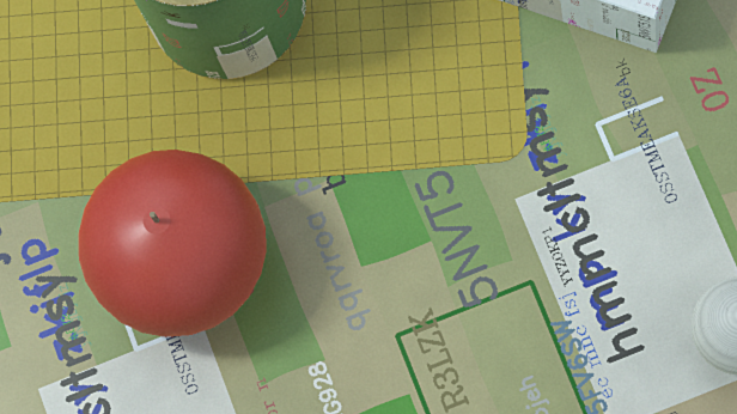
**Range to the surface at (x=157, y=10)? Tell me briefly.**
Roughly 119.4 cm from the viewpoint.

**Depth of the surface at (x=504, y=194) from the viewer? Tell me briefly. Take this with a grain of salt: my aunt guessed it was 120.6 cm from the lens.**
Approximately 125 cm.

